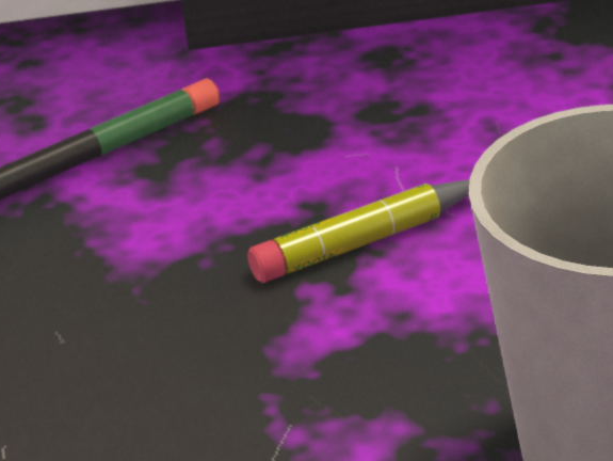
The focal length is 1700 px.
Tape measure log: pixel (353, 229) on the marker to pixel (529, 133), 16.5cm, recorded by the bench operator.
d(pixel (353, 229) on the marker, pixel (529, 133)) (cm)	16.5
